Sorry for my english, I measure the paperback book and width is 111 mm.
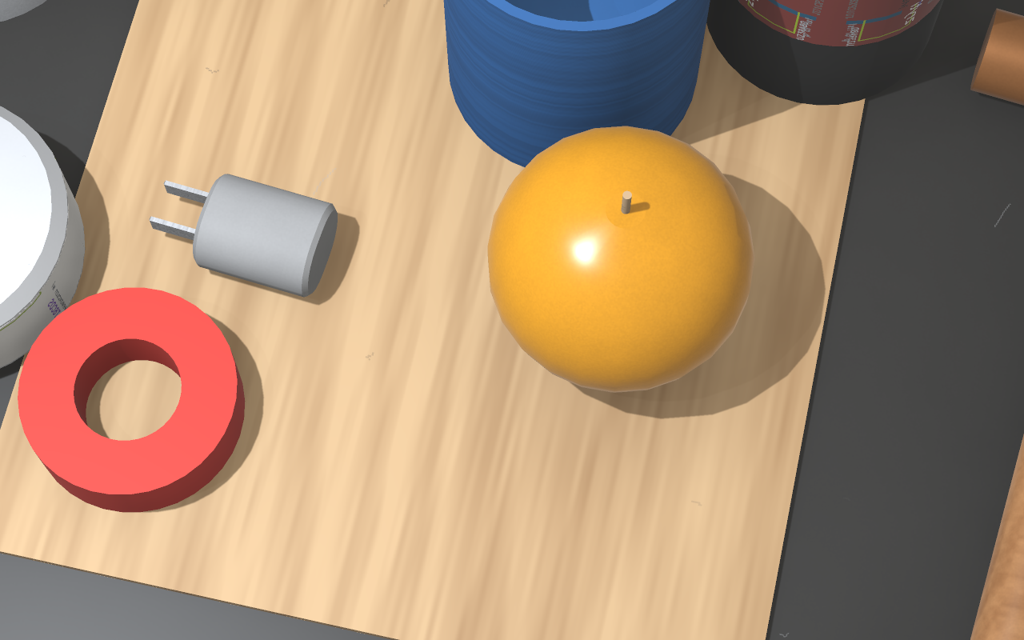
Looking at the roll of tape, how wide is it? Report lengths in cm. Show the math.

Distance from the camera: about 63.4 cm
Endpoints: (35, 451), (229, 348)
Size in pixels = sqrt((229 - 35)^2 + (451 - 348)^2) = 220 px
Focal length: about 2140 px
True size = distance from the camera * size in pixels / focal length = 63.4 * 220 / 2140 = 6.5 cm
